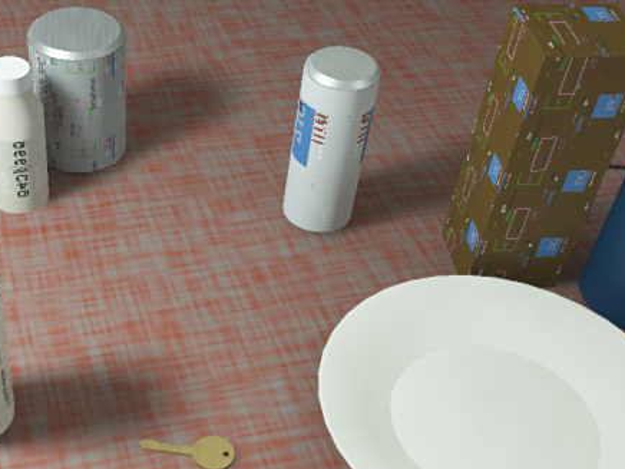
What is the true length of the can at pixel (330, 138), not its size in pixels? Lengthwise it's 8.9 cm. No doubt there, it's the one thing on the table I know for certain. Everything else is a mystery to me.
From what you told me, 8.9 cm.

